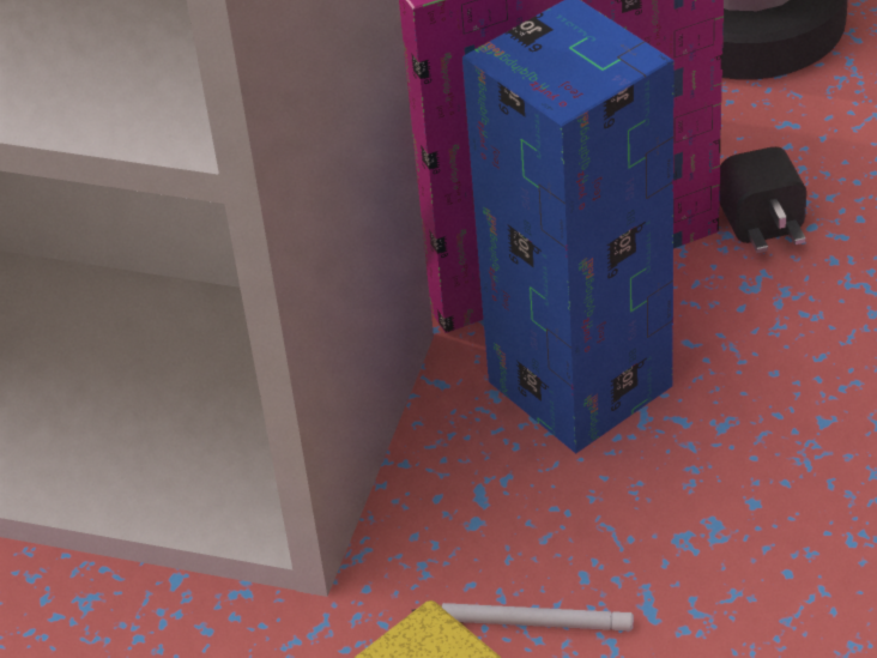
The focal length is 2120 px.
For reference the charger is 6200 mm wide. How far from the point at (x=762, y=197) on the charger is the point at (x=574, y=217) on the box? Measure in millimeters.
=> Roughly 219 mm in a straight line.
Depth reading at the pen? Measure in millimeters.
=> Depth: 986 mm.
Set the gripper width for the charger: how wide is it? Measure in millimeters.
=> I think there's been a mix-up: it looks like 47 mm, not 6200 mm.
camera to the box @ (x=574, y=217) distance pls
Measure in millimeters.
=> That's 967 mm.
